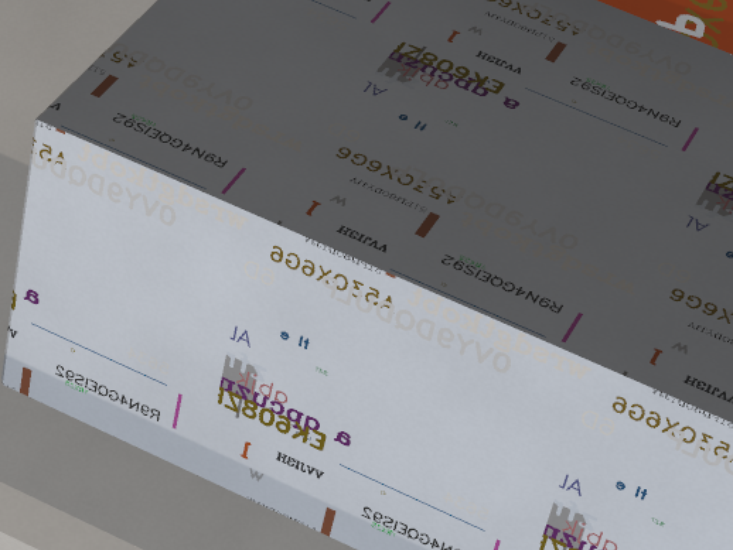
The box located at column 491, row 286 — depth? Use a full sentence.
The box located at column 491, row 286 has a depth from the camera of 443 mm.
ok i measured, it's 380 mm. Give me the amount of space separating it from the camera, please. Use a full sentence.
In camera coordinates, the box located at column 491, row 286 has a depth of 380 mm.
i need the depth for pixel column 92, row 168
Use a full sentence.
The distance between the lens and pixel column 92, row 168 is 391 mm.
